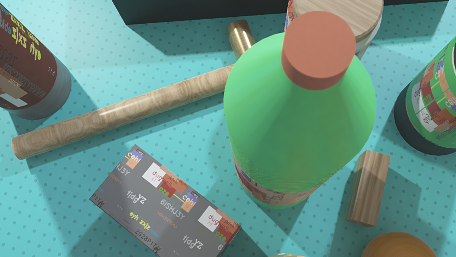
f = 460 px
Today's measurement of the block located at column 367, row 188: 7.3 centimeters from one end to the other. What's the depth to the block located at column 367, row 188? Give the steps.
Real span ≈ 7.3 cm (given)
Opposite edges: (359, 225), (376, 152)
Span in the image = √((376 - 359)² + (225 - 152)²) = 75 px
Distance from the camera = focal length × real span / span in the image = 460 × 7.3 / 75 = 44.8 cm
